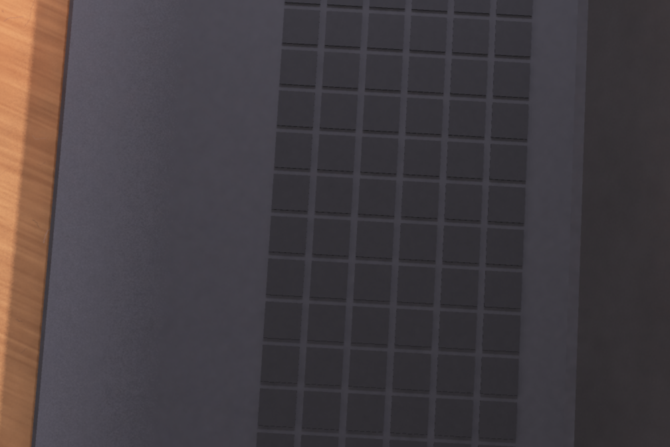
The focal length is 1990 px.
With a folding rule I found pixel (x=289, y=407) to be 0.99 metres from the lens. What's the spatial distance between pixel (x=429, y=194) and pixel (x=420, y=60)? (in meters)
0.071

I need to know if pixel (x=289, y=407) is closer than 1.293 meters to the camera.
Yep

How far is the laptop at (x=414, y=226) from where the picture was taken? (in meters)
1.008

